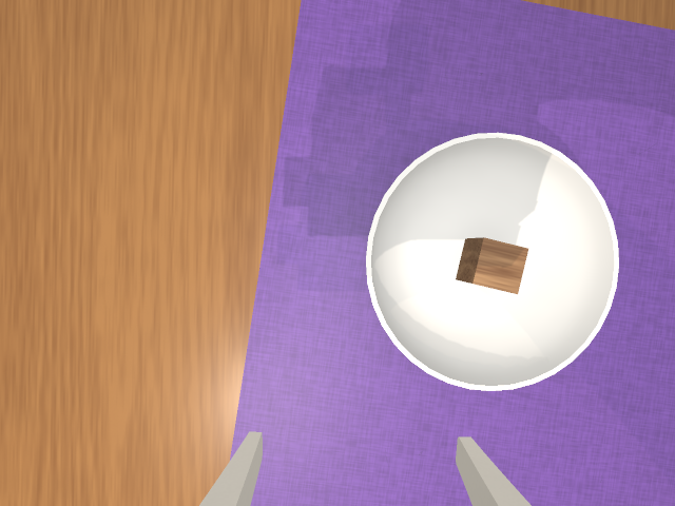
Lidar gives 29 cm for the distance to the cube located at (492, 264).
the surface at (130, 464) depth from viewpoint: 32 cm
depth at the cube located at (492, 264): 29 cm
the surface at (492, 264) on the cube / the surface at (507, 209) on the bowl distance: 6.4 cm
